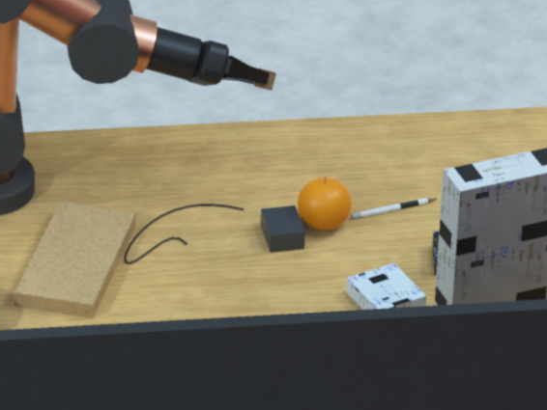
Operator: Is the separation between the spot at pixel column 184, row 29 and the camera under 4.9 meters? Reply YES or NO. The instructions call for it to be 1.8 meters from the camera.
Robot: NO
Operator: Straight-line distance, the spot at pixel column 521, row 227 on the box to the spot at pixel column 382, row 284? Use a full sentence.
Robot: As the crow flies, the spot at pixel column 521, row 227 on the box to the spot at pixel column 382, row 284 is 0.26 meters.
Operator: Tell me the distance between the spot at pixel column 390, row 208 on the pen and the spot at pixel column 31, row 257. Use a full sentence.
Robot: The 3D distance between the spot at pixel column 390, row 208 on the pen and the spot at pixel column 31, row 257 comes to 0.51 meters.
